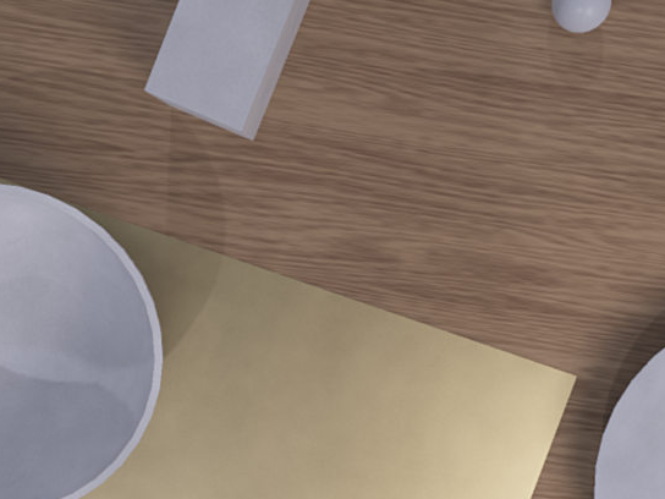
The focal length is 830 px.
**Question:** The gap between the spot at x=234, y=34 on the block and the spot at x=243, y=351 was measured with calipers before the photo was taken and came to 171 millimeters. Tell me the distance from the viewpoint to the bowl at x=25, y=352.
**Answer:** about 446 millimeters

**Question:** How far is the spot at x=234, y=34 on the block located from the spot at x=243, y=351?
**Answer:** 171 millimeters

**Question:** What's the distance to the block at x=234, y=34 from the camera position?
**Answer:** about 376 millimeters

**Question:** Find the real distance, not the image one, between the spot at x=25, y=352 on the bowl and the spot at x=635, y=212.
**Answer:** about 341 millimeters

